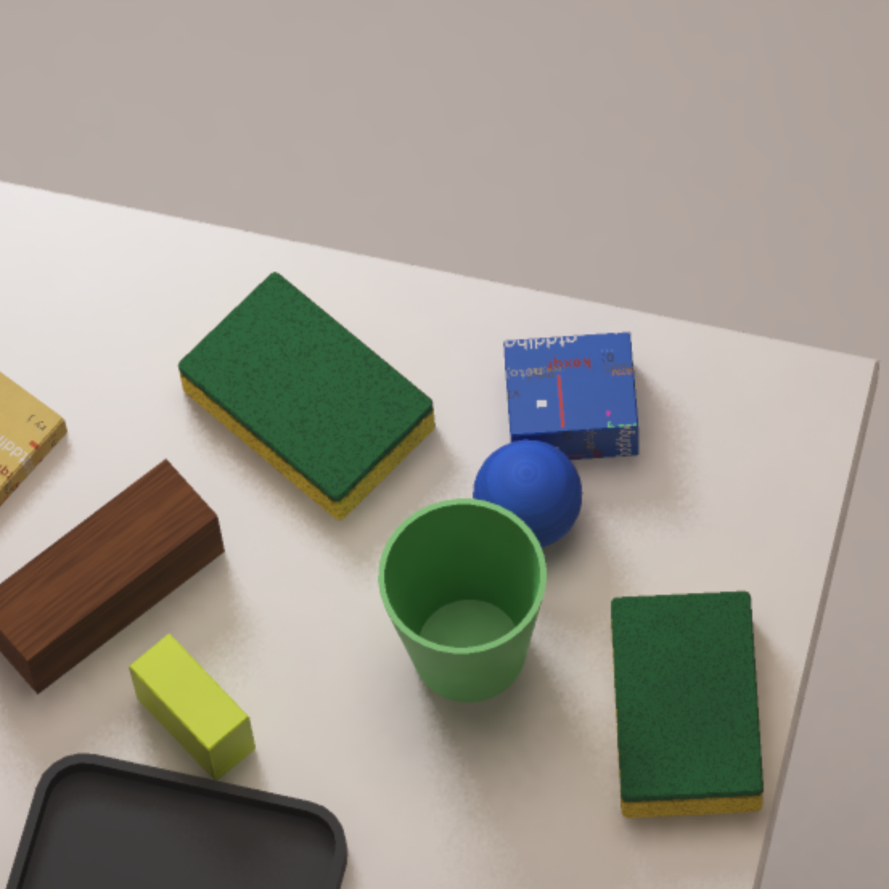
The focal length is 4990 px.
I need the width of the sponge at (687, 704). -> Approximately 7 cm.
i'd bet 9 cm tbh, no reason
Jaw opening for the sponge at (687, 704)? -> Approximately 7 cm.
